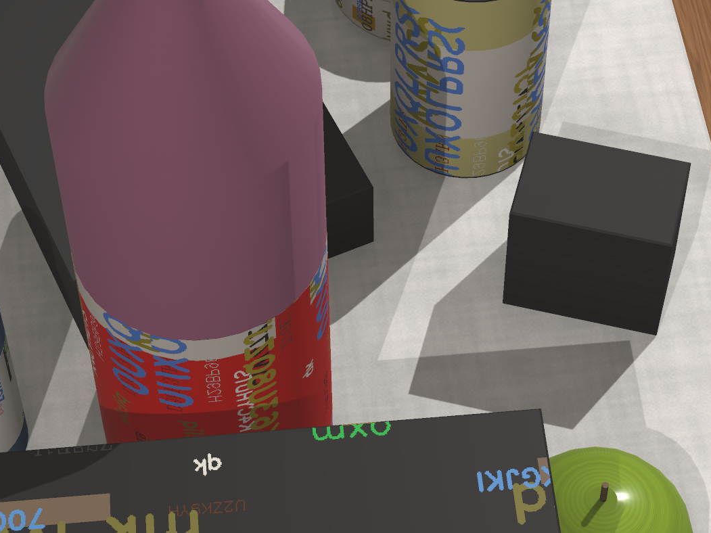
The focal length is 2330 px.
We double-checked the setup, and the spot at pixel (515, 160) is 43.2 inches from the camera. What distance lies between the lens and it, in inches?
From what you told me, 43.2 inches.

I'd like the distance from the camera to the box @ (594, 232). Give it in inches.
39.3 inches from the camera.

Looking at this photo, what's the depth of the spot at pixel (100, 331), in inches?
That's 34.3 inches.

